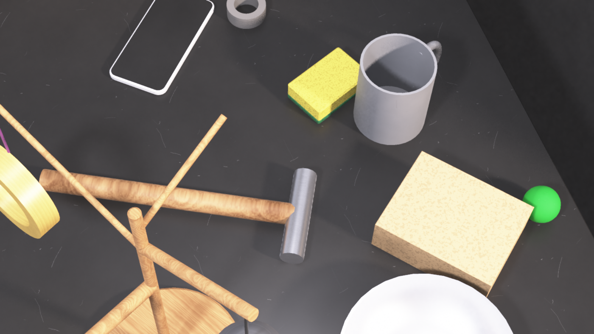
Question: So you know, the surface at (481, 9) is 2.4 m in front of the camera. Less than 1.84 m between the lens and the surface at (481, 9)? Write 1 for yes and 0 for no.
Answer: 0

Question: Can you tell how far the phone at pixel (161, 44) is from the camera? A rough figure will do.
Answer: Depth: 1.67 m.

